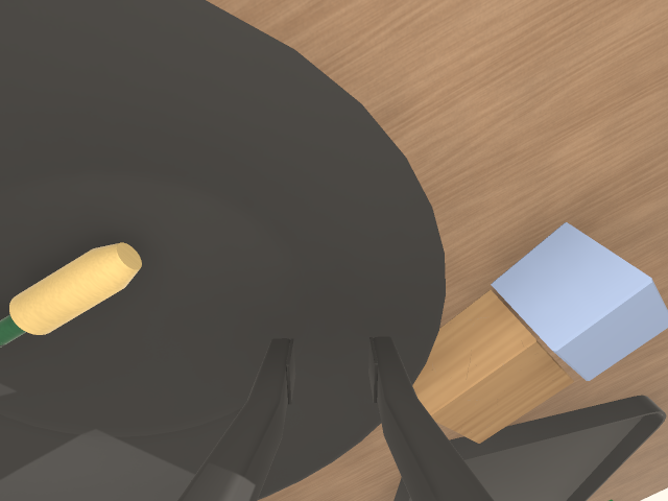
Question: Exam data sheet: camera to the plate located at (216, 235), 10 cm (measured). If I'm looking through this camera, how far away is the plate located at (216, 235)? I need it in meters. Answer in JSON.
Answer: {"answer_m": 0.1}

